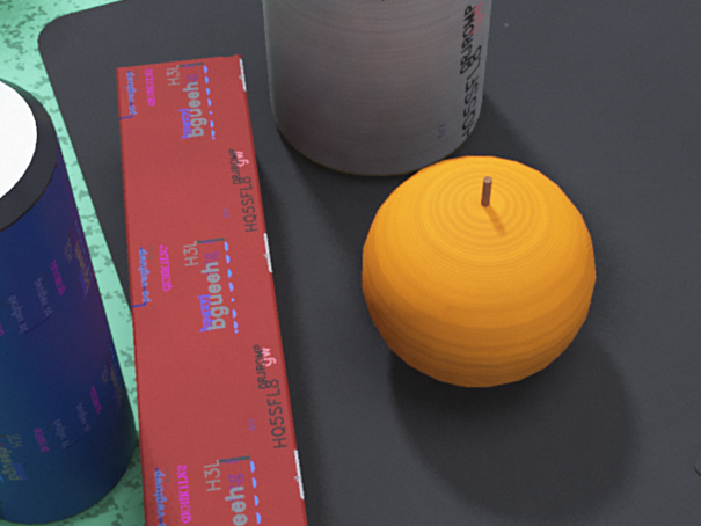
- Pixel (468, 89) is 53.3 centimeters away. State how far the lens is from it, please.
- 53.3 centimeters
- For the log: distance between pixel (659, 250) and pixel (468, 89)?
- about 9.8 centimeters
